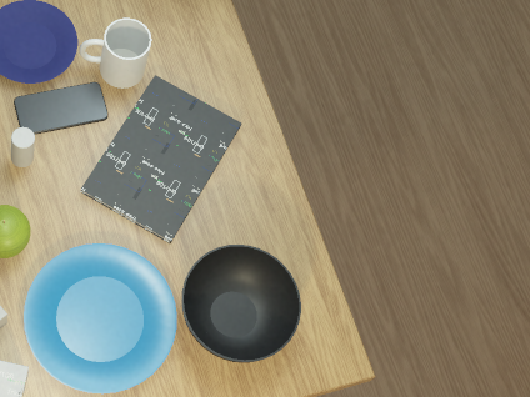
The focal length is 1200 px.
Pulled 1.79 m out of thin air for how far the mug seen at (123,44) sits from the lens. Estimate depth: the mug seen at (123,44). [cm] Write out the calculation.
Physical span ≈ 10.7 cm
Opposite edges: (100, 73), (146, 27)
Apparent span = √((146 - 100)² + (73 - 27)²) = 65 px
Distance from the camera = focal length · physical span / apparent span = 1200 · 10.7 / 65 = 197.5 cm
